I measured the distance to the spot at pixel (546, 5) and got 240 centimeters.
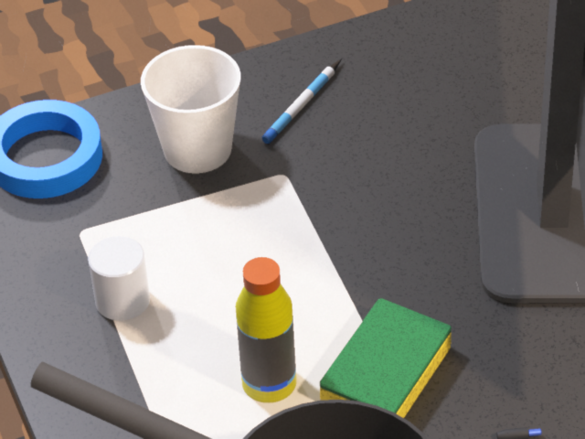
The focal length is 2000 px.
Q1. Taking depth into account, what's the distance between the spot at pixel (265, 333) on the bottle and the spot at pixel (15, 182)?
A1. Approx. 42 centimeters

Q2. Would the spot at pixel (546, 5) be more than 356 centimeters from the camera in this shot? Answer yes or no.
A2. No

